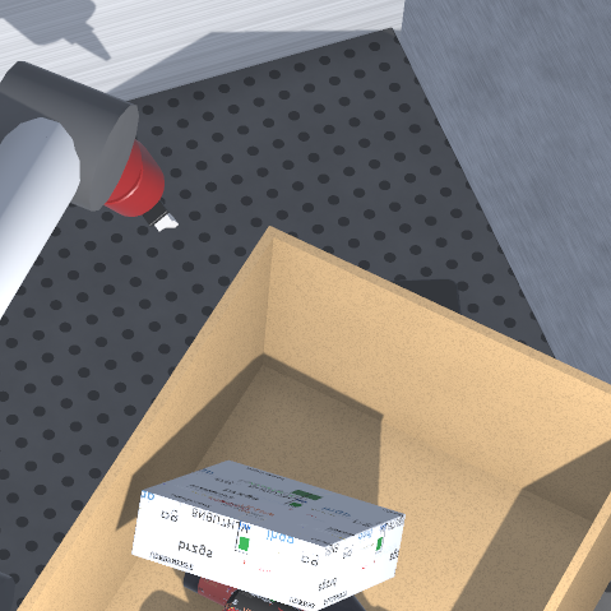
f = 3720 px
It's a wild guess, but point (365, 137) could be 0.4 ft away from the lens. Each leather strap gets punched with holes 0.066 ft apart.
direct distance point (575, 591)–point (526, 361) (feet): 0.7
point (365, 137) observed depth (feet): 12.2
